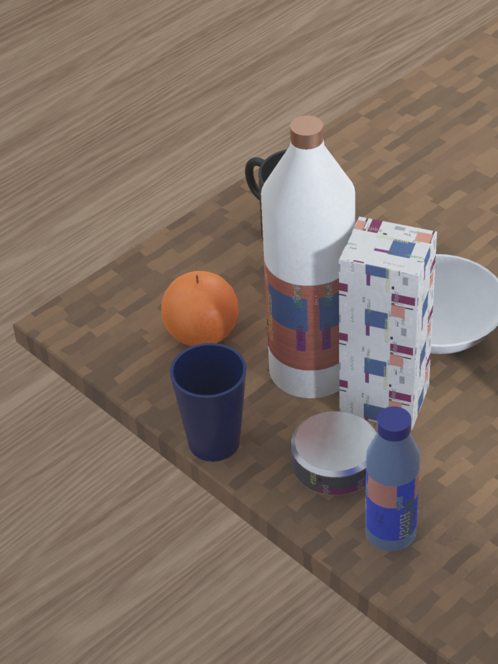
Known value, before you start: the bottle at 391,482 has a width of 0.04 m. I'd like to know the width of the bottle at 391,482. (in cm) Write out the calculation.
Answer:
True size ≈ 4.0 cm (as stated)
So the width is 4.0 cm.
